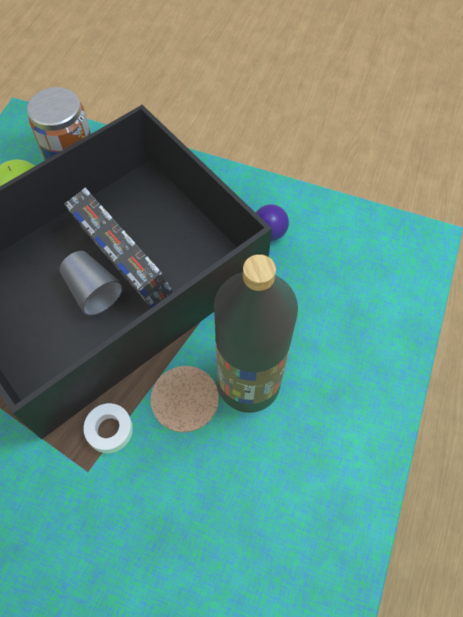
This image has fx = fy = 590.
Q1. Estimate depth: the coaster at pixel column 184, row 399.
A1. The range from the camera to the coaster at pixel column 184, row 399 is 80.8 cm.

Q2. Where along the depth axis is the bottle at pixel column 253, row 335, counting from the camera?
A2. The camera sees the bottle at pixel column 253, row 335 at a depth of 58.9 cm.

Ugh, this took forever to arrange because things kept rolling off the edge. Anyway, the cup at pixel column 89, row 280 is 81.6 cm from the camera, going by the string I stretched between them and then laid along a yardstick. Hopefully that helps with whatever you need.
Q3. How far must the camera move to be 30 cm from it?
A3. Going by the figure you gave, it's 51.6 cm.

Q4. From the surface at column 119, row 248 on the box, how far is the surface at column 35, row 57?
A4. Going straight from the surface at column 119, row 248 on the box to the surface at column 35, row 57 covers 190.7 cm.

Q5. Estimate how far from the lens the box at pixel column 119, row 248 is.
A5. The camera is separated from the box at pixel column 119, row 248 by 80.9 cm.

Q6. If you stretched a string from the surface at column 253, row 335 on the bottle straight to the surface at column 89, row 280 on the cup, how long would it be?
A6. From the surface at column 253, row 335 on the bottle to the surface at column 89, row 280 on the cup it is 32.2 cm.

